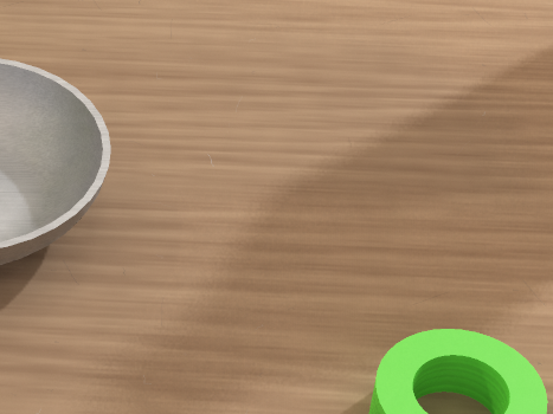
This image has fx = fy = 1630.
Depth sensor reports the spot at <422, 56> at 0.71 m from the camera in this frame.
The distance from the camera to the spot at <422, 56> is 0.71 m.
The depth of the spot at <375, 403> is 0.544 m.
